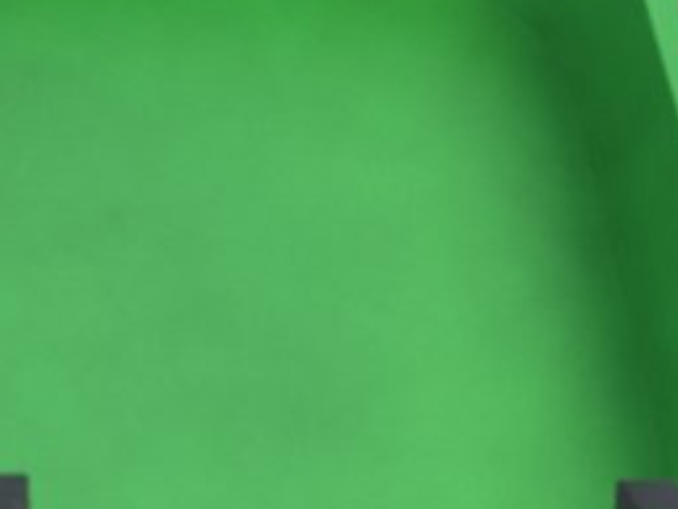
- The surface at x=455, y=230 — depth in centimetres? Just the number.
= 23.3
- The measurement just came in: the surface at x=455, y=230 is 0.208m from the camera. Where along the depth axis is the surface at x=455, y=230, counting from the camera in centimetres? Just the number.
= 20.8
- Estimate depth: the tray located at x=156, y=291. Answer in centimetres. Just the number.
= 18.7
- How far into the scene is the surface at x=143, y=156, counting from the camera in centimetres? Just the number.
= 19.8
